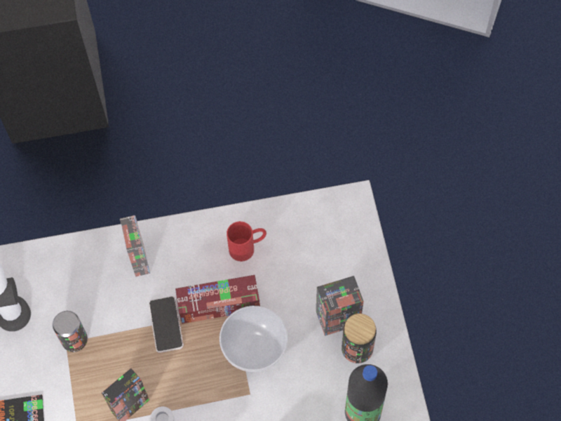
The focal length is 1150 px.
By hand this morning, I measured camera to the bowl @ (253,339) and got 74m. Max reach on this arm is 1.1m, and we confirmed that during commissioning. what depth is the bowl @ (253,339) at It looks closer to 2.84m, so I'd double-check that 74m.
